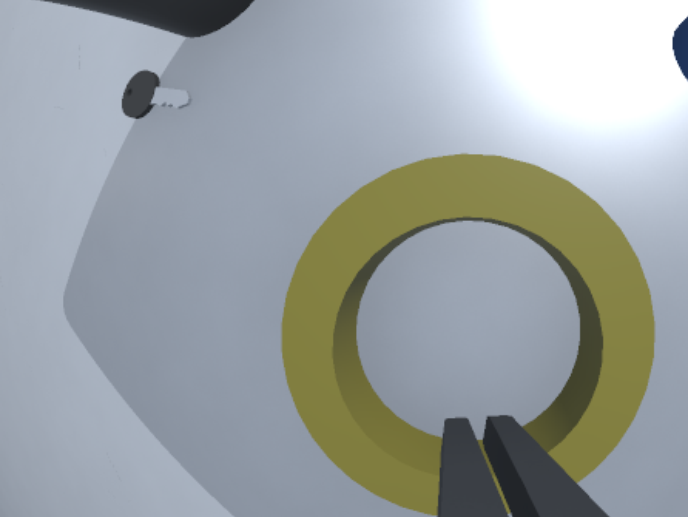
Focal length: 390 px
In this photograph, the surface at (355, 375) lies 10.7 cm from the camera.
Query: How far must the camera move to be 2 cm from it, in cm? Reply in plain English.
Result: Going by the figure you gave, it's 8.7 cm.
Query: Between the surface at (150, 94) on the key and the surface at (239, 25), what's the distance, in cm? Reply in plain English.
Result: Straight line: 4.4 cm.
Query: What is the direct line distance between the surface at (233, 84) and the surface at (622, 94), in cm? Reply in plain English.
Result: 12.4 cm
